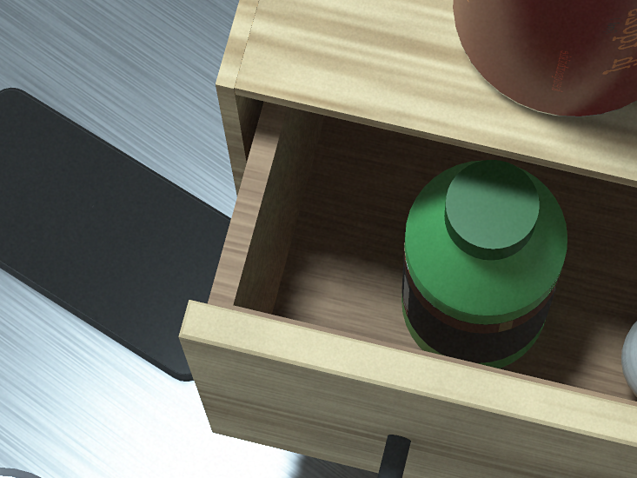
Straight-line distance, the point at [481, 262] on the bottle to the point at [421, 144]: 13 centimetres.
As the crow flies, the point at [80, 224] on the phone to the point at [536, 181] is 31 centimetres.
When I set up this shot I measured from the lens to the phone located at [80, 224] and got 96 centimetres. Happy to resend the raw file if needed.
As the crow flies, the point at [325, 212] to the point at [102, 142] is 21 centimetres.
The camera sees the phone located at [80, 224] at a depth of 96 centimetres.
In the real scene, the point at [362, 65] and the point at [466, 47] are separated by 3 centimetres, point to point.
